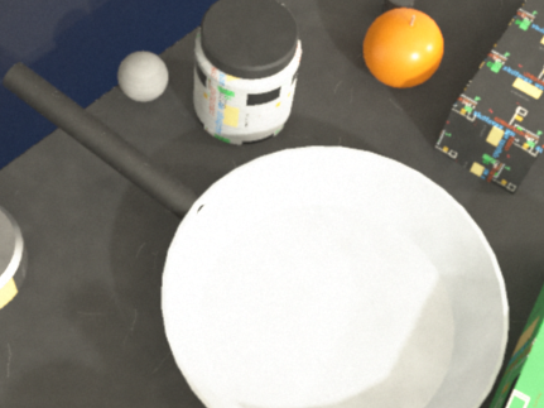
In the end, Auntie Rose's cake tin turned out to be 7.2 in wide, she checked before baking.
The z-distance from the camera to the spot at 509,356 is 26.8 in.
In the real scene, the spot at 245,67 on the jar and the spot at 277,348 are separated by 7.9 in, point to point.
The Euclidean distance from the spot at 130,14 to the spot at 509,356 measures 19.6 in.
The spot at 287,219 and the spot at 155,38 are 14.3 in apart.
